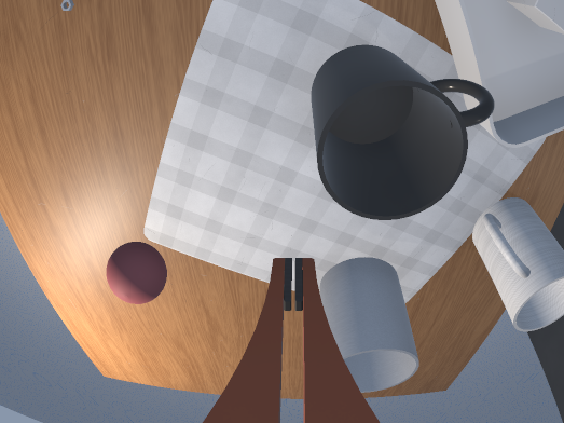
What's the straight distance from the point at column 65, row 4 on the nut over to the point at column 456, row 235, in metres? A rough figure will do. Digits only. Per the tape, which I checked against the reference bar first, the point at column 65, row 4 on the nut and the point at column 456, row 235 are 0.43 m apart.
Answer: 0.43
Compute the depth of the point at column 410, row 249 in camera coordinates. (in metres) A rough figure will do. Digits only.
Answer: 0.35
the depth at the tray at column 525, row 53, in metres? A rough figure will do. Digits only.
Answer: 0.22
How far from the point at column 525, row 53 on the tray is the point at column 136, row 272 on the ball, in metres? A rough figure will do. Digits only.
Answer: 0.4
